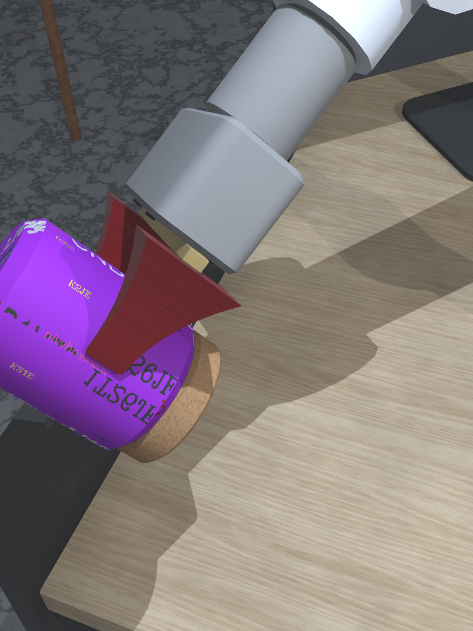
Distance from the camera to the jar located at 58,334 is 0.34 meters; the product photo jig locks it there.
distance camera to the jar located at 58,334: 0.34 meters
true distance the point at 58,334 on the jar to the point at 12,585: 0.302 meters
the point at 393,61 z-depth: 0.847 meters
